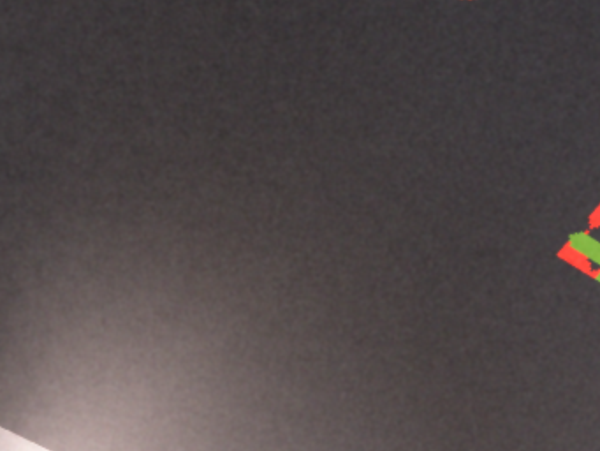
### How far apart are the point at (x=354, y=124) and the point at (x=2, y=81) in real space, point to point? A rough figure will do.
Roughly 3 centimetres

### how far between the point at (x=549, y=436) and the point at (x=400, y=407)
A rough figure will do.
Roughly 2 centimetres

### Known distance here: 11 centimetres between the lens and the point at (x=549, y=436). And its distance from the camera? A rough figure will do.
11 centimetres

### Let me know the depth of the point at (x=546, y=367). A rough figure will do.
Roughly 11 centimetres

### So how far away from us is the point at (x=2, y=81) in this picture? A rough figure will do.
Roughly 9 centimetres

